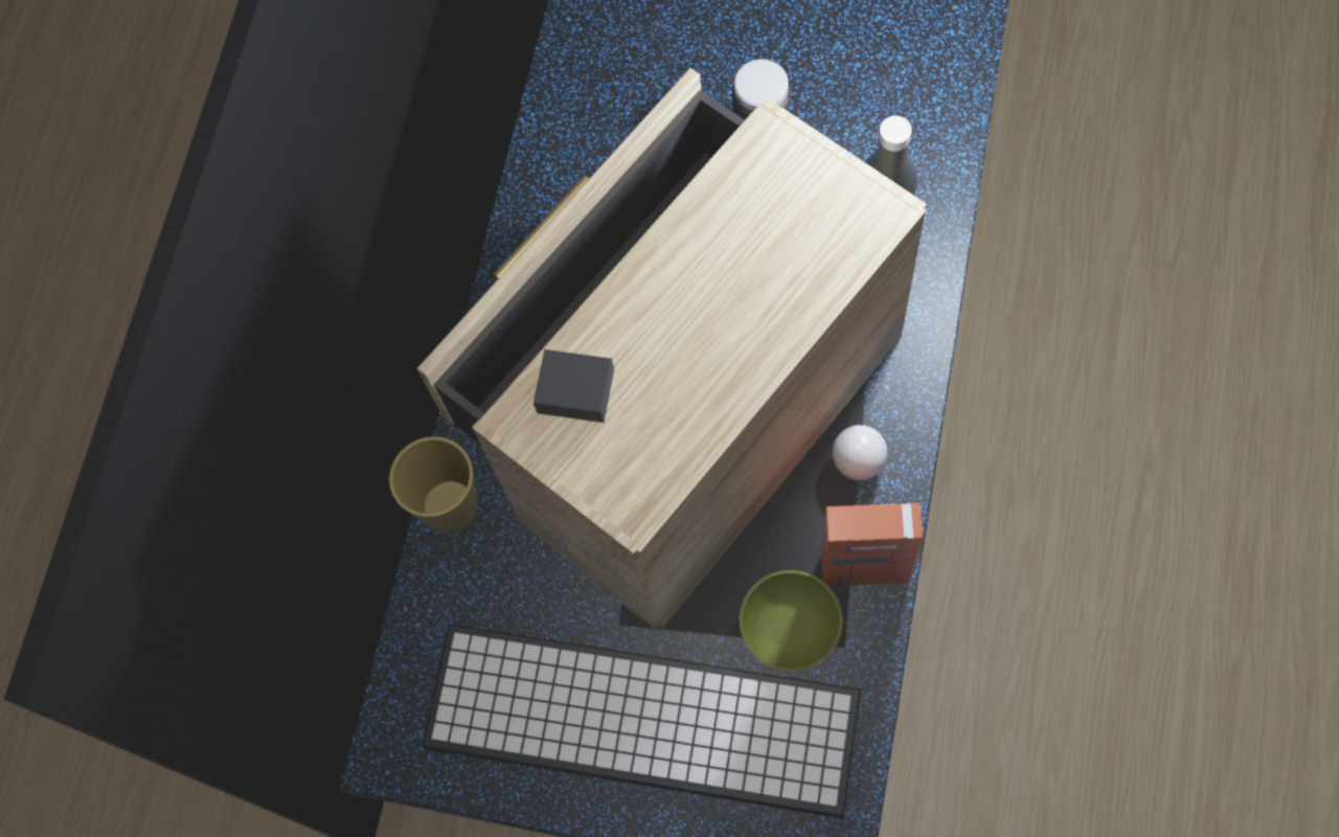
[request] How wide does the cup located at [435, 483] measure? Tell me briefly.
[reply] About 0.1 m.
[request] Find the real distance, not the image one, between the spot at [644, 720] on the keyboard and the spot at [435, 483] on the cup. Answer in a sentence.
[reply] It's about 0.35 m.
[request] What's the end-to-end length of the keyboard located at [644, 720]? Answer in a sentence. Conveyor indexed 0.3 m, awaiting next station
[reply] I make the keyboard located at [644, 720] about 0.43 m.
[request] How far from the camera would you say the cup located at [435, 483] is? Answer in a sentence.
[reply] The depth is 1.79 m.
